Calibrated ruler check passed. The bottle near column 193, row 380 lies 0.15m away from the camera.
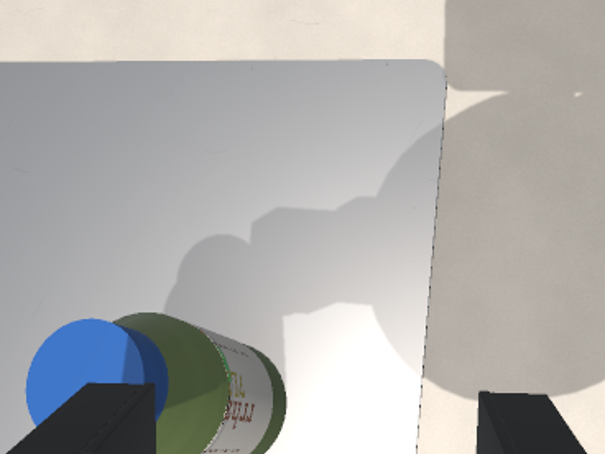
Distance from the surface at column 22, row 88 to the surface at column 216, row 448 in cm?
13.7
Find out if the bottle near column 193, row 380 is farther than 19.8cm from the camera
nope
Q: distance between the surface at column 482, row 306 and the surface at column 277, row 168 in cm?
6.6
